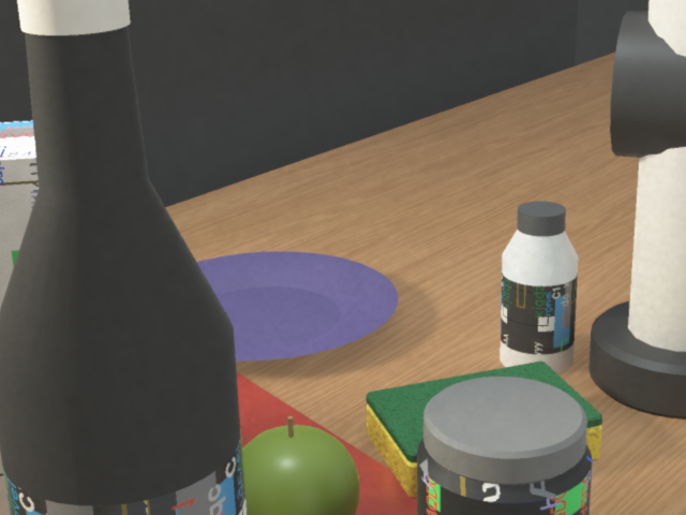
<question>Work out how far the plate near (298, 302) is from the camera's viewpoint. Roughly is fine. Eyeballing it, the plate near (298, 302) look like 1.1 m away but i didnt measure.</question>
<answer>Approximately 0.84 m</answer>
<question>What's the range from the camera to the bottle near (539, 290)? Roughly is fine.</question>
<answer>Approximately 0.71 m</answer>
